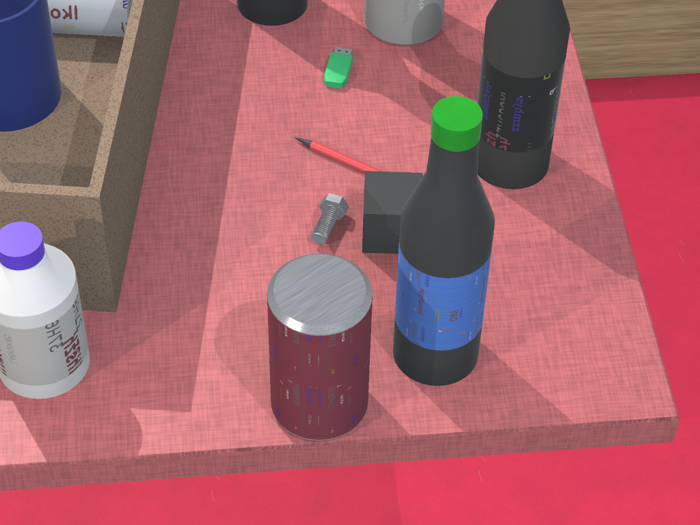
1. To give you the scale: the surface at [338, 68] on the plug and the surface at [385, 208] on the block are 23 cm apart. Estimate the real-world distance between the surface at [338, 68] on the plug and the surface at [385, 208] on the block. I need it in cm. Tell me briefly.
According to the information above, 23 cm.
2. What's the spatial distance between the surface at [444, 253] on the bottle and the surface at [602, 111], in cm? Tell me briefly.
174.5 cm
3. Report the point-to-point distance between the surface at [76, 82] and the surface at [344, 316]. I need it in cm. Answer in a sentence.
It comes to 49.8 cm.
